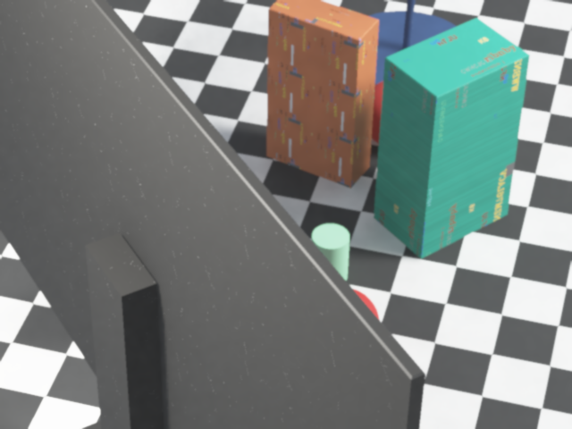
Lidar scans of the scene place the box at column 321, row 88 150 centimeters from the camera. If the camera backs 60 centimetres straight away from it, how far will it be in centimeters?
210 centimetres.
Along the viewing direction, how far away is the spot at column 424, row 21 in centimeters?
Approximately 173.4 centimetres.
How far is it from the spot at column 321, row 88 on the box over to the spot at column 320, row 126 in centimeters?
Approximately 4.3 centimetres.
